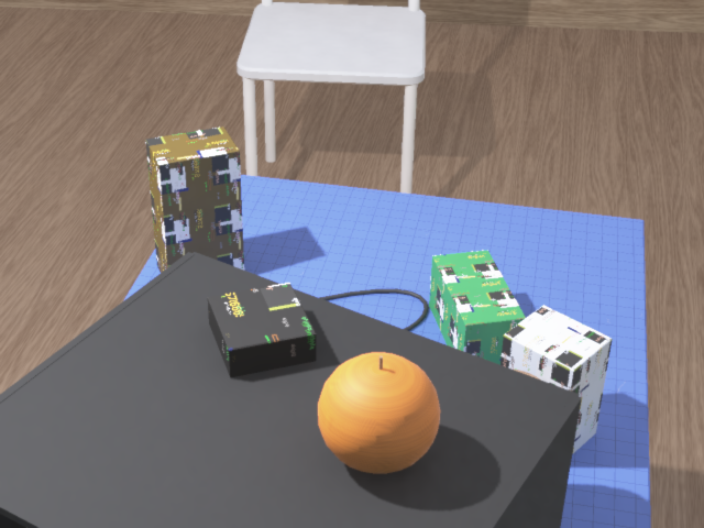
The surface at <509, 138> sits 345.5 cm from the camera.
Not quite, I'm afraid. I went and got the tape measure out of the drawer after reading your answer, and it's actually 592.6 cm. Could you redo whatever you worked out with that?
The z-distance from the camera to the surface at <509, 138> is 592.6 cm.
